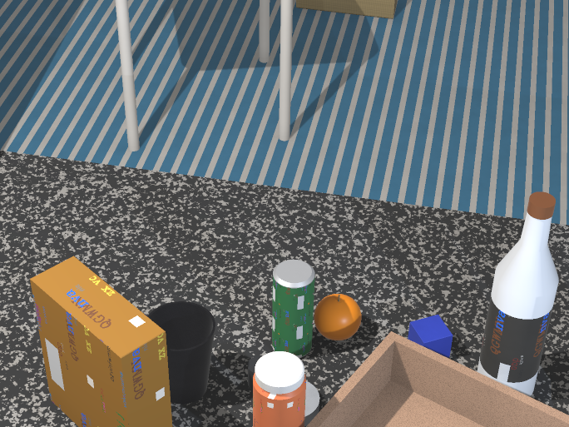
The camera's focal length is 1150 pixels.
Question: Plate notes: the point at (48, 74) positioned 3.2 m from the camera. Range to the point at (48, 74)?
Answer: It's 3.2 m, as stated.

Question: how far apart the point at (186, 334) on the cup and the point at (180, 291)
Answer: I get 0.16 m.

